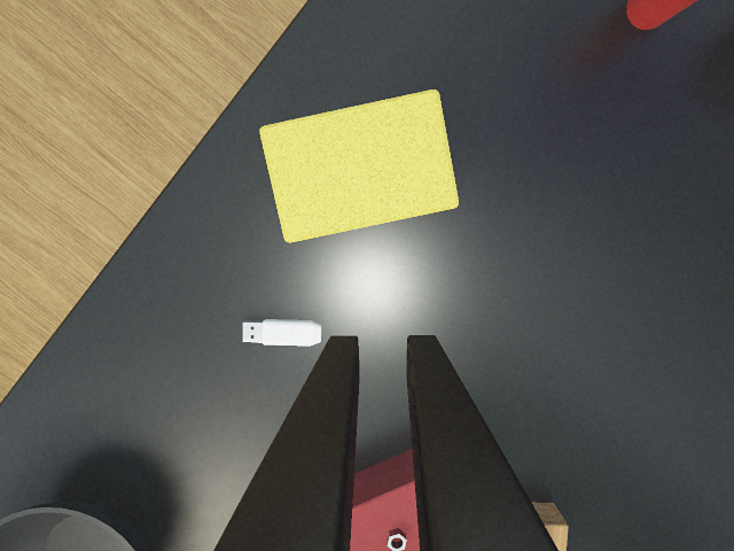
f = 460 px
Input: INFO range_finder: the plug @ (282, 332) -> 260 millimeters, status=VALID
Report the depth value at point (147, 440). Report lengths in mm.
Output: approximately 277 millimeters
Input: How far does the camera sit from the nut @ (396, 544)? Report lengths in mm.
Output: approximately 246 millimeters
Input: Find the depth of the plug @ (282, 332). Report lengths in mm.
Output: 260 millimeters
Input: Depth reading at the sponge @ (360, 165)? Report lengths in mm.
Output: approximately 229 millimeters
